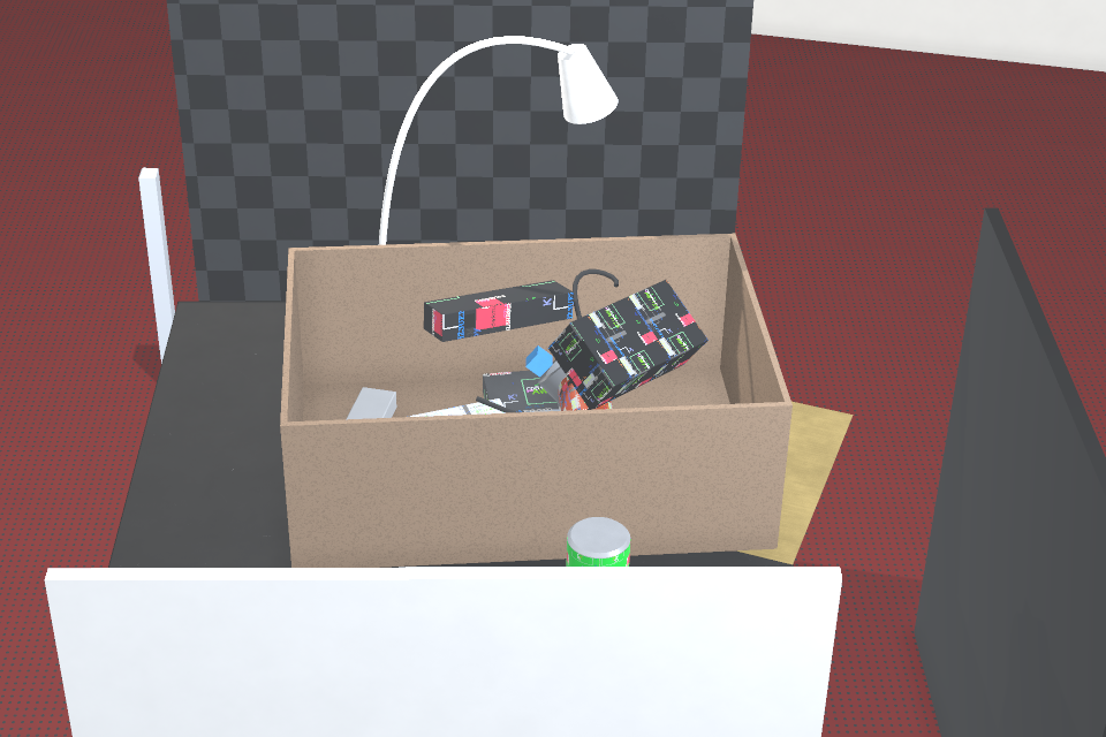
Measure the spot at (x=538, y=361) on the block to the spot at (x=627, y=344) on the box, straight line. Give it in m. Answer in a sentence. The distance is about 0.23 meters.
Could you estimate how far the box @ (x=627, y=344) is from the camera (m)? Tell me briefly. 2.34 meters.
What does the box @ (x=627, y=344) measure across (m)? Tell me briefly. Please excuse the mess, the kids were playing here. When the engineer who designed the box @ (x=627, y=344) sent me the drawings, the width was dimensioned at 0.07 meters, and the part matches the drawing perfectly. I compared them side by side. 0.07 meters wide.
